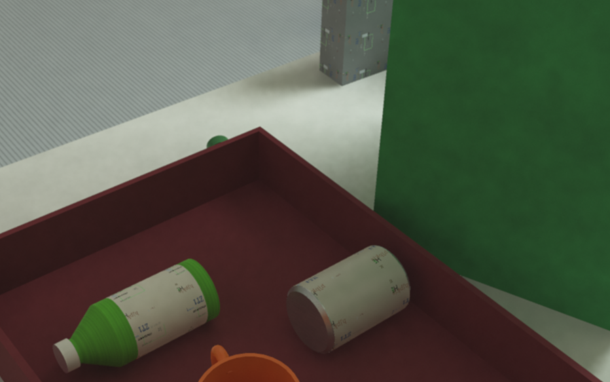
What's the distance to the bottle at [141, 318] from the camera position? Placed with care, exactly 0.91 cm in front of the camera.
0.91 cm can't be right. It looks like about 0.906 meters.
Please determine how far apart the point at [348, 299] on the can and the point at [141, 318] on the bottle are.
about 0.2 meters
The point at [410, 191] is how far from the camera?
about 1.029 meters
